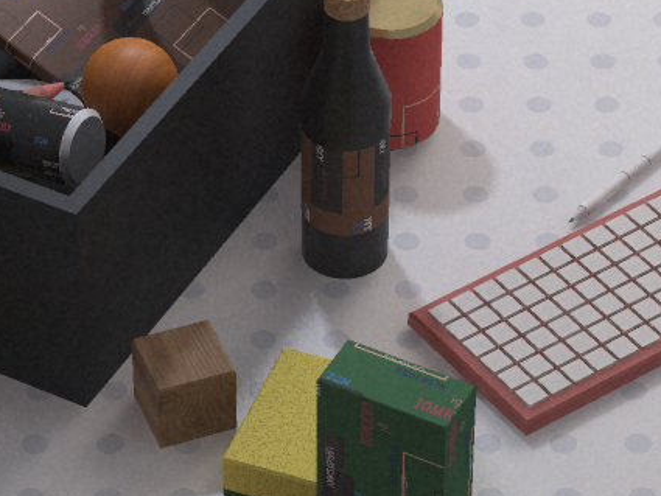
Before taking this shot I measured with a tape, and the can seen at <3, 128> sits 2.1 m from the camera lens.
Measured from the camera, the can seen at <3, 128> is 2.1 m away.
